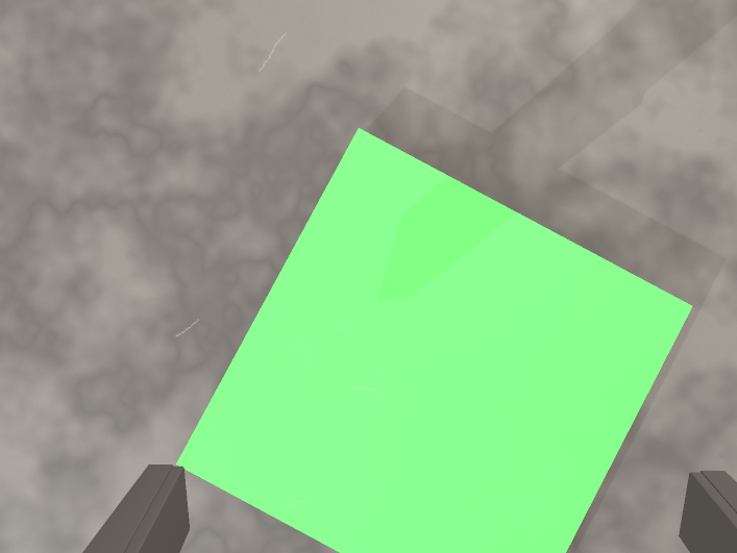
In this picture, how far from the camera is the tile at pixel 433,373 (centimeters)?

14.2 centimetres

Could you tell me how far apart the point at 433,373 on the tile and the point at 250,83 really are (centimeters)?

8.4 centimetres

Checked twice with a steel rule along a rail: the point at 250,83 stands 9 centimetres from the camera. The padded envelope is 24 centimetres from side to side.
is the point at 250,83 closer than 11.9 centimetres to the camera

yes

